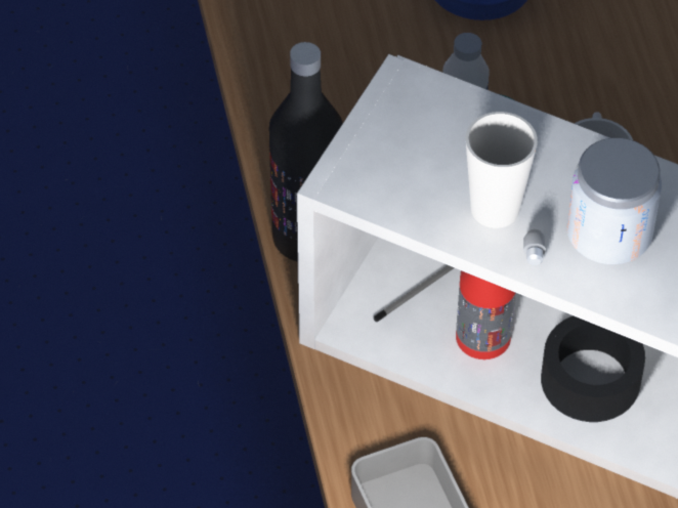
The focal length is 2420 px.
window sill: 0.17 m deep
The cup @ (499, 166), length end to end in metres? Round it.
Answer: 0.1 m
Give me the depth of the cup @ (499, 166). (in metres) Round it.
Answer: 2.3 m
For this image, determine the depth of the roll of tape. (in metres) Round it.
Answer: 2.5 m
